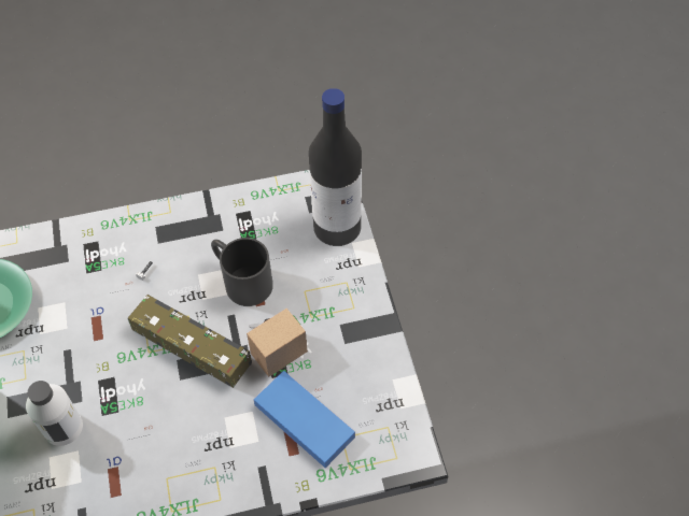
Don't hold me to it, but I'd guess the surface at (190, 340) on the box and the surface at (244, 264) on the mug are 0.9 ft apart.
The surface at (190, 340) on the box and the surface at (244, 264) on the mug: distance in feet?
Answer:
0.5
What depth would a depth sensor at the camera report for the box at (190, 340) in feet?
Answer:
4.4
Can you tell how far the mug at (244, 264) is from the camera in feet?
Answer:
4.8
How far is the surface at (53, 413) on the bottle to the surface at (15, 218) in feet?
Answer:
4.9
